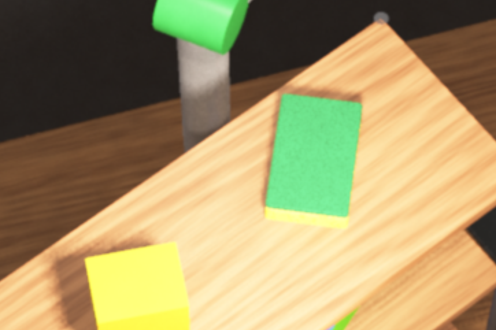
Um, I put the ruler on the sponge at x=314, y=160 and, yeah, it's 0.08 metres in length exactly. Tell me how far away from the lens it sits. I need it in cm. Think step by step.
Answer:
Real span = 8.0 cm (your figure)
Edge pixels: (305, 222), (322, 98)
Span in the image = sqrt((322 - 305)^2 + (222 - 98)^2) = 125 px
Focal length: about 2610 px
Distance from the camera = focal length * real span / span in the image = 2610 * 8.0 / 125 = 167.0 cm
